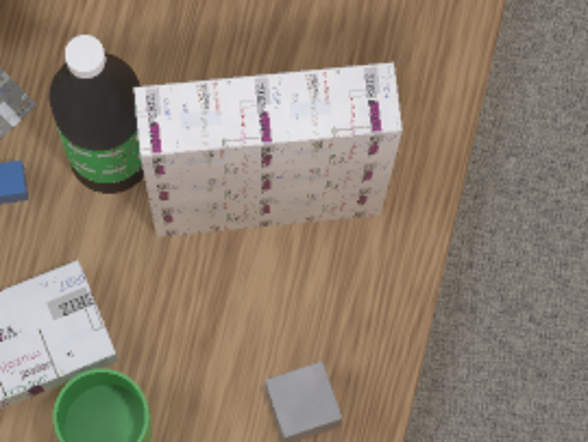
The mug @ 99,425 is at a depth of 1.84 meters.
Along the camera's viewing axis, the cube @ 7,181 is 1.86 meters out.
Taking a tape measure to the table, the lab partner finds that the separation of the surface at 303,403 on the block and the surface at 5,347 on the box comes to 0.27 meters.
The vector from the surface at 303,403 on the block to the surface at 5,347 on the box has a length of 0.27 meters.
